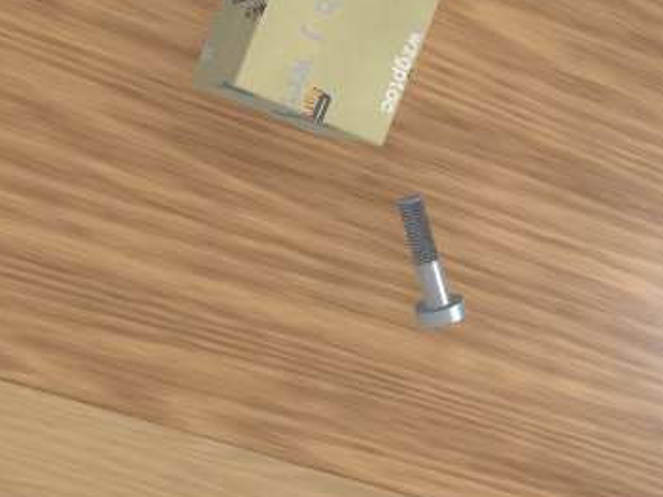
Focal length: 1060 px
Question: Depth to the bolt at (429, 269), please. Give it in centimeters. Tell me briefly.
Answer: Depth: 48.1cm.

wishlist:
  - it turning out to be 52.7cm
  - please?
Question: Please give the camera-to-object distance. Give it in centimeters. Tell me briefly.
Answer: Roughly 48.1cm.

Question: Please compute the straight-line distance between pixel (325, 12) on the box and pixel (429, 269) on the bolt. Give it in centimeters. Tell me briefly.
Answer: Just about 15.1cm.

